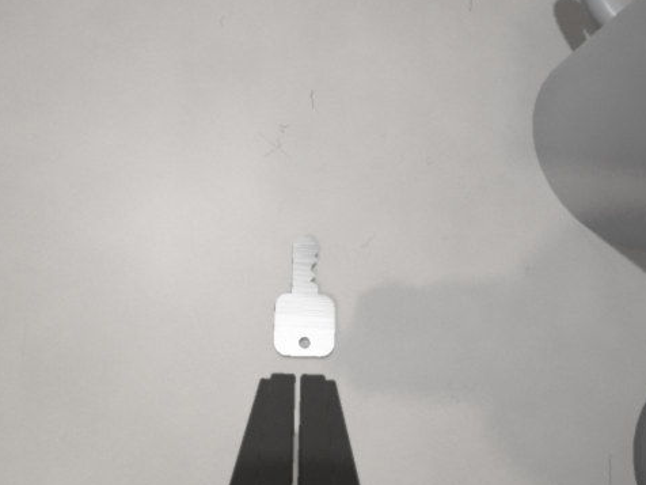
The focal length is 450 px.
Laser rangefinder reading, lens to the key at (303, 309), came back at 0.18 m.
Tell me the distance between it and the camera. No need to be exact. The stated value is 0.18 m.
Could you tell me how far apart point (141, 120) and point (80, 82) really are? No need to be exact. It comes to 0.03 m.
